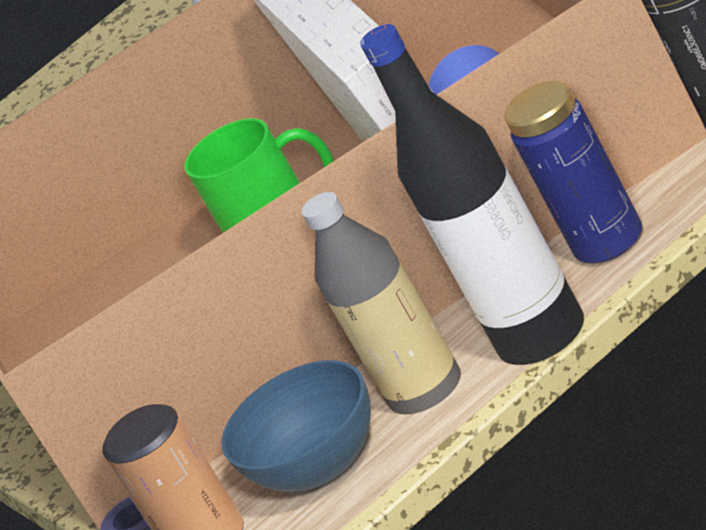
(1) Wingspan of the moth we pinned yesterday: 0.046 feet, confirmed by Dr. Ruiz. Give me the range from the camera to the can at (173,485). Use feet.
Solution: I'd estimate 8.6 feet.
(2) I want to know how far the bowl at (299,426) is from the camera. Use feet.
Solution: Around 9 feet.
